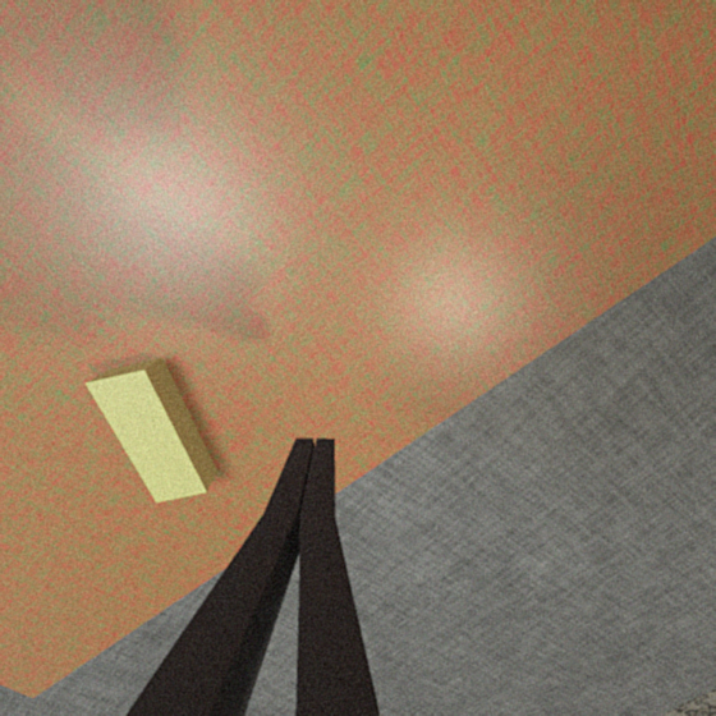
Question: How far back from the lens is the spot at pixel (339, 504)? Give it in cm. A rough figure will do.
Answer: I'd estimate 22 centimeters.

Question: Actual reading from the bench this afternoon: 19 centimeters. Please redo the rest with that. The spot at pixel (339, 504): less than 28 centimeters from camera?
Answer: Yep.

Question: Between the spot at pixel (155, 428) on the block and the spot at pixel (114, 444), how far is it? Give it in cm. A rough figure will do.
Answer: 4 centimeters

